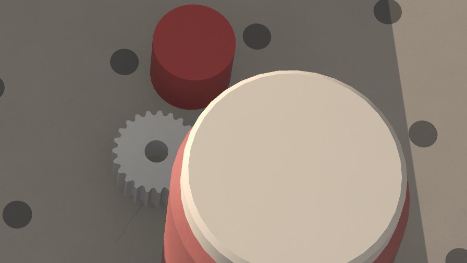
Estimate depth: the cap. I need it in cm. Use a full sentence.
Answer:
The range from the camera to the cap is 92.3 cm.
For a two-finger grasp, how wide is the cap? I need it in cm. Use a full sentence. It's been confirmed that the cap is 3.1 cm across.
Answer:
Measured across, the cap comes to 3.1 cm.
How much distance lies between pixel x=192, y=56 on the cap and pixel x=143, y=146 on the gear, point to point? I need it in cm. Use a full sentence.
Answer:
Taking depth into account, pixel x=192, y=56 on the cap and pixel x=143, y=146 on the gear are 3.9 cm apart.
